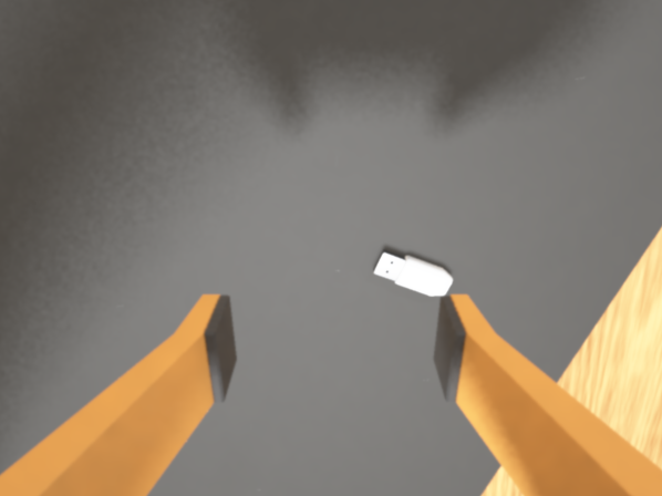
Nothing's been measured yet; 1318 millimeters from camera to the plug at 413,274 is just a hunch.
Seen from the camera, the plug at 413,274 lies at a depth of 219 millimeters.
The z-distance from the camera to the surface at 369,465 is 288 millimeters.
